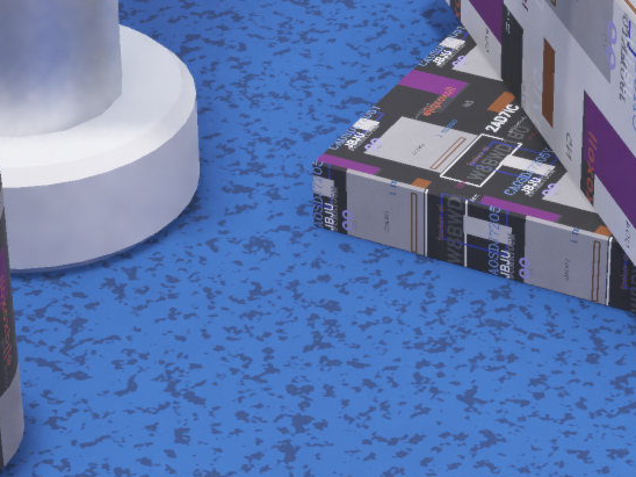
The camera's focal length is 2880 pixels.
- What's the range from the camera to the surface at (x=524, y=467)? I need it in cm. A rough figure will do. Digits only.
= 74
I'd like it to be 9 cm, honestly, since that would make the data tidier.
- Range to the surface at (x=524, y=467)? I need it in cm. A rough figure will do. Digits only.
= 74
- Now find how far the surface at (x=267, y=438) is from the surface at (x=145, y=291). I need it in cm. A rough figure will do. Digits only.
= 8
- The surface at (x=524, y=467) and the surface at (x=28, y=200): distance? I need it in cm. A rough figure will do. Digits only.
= 16
